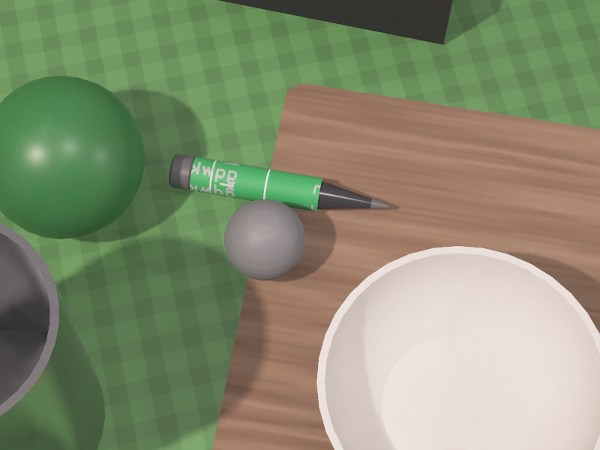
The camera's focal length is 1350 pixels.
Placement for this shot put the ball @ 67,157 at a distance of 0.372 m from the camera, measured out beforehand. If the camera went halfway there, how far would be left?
0.186 m
